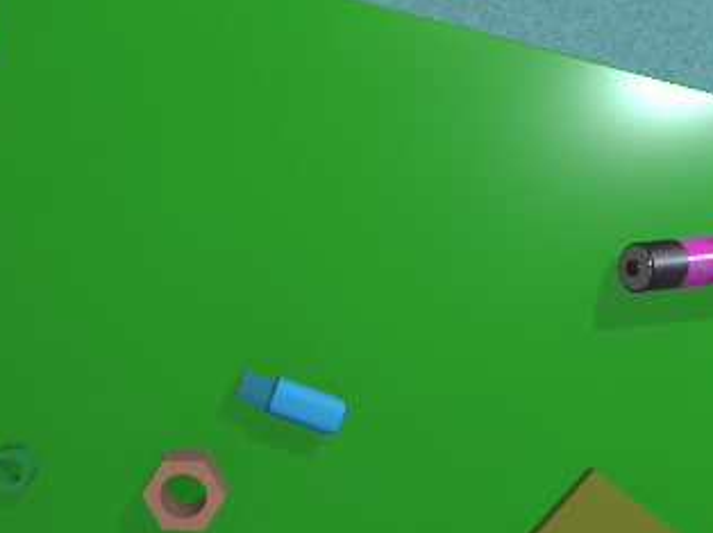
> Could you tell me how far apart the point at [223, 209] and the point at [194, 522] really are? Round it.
approx 14 cm
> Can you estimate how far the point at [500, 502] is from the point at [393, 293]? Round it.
I get 11 cm.
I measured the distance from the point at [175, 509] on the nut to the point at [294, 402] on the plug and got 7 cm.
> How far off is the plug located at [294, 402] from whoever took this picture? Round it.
It's 22 cm away.
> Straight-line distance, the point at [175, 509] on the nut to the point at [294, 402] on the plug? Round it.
No need to estimate: it's 7 cm.
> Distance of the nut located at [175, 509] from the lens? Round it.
21 cm from the camera.
